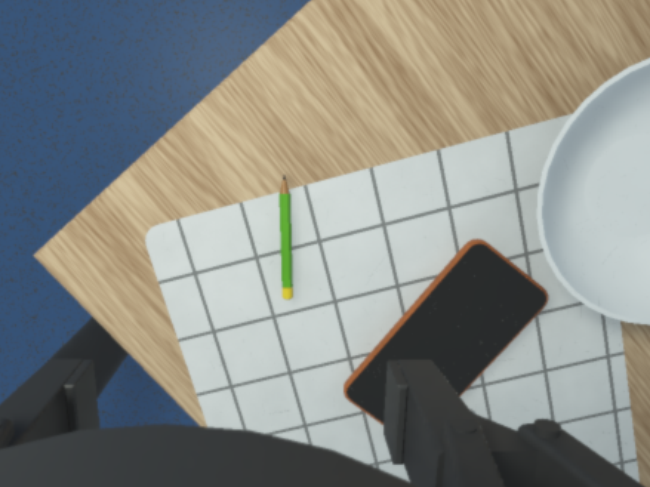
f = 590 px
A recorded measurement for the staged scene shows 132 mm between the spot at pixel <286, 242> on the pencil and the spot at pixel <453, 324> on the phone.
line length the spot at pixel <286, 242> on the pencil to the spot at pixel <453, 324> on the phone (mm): 132
